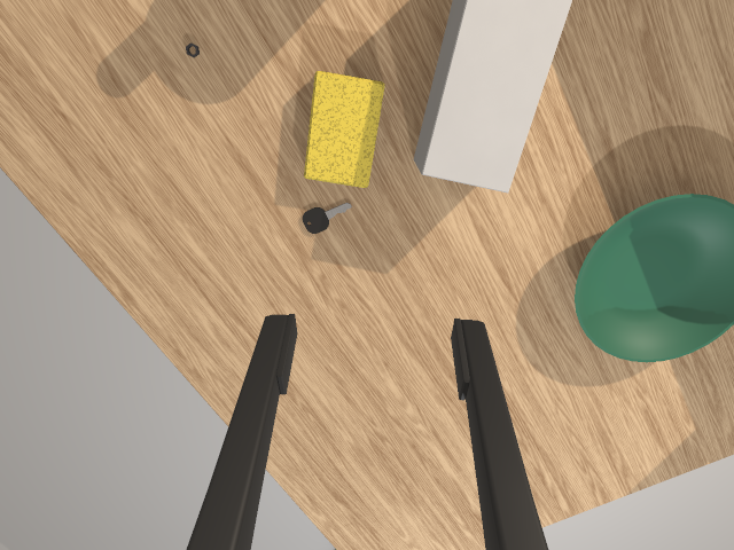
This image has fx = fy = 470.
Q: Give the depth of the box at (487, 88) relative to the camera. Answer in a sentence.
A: The box at (487, 88) is at a depth of 34.8 cm.
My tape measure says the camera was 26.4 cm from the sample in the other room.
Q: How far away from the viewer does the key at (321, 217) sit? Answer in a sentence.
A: The distance between the lens and the key at (321, 217) is 45.7 cm.
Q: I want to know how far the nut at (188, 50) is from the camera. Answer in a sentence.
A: The nut at (188, 50) sits 40.1 cm from the camera.
